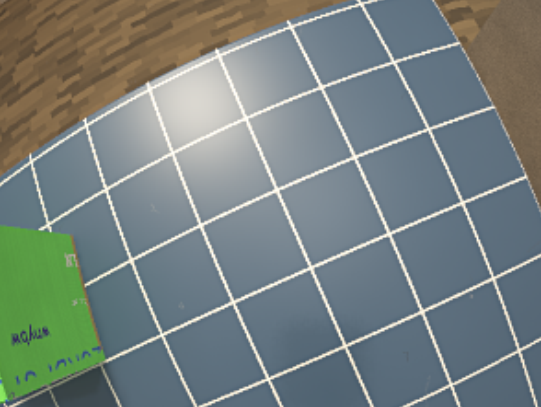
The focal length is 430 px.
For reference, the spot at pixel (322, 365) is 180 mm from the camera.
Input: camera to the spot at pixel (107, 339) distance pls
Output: around 194 mm
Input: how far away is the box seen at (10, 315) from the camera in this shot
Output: around 136 mm
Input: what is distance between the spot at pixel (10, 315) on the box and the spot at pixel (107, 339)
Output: around 66 mm
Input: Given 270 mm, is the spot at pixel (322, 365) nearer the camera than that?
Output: yes
